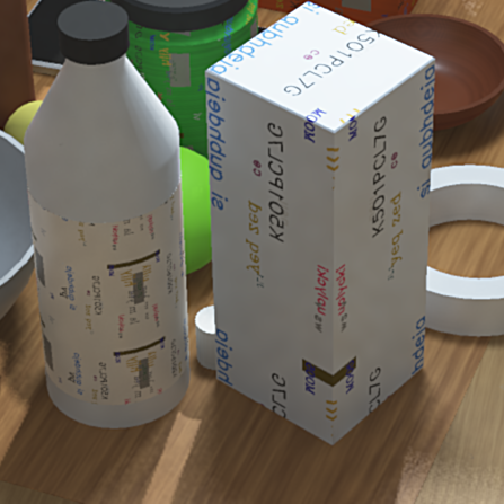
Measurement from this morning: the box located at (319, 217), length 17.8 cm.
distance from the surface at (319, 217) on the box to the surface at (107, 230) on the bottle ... 8.4 cm
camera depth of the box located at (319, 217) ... 87.8 cm
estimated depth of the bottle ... 89.3 cm
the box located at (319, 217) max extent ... 17.8 cm
